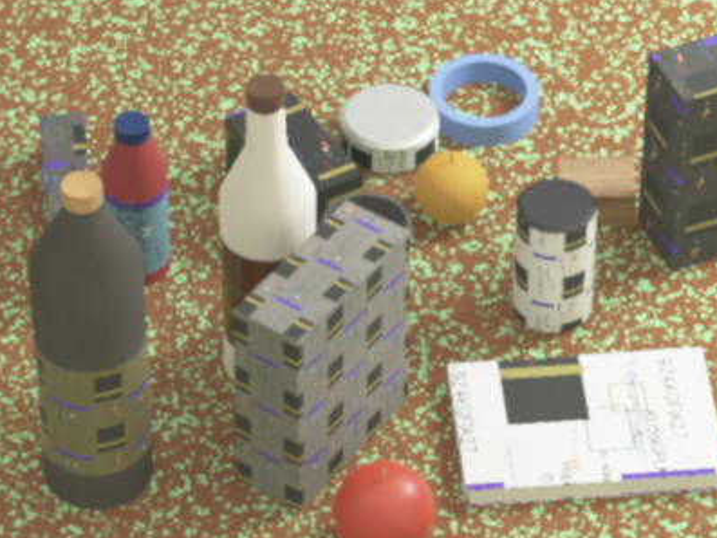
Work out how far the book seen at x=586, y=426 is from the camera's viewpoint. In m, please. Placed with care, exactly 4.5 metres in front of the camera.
4.5 metres
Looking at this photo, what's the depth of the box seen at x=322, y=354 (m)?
4.33 metres
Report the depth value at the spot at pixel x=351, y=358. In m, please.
4.39 metres
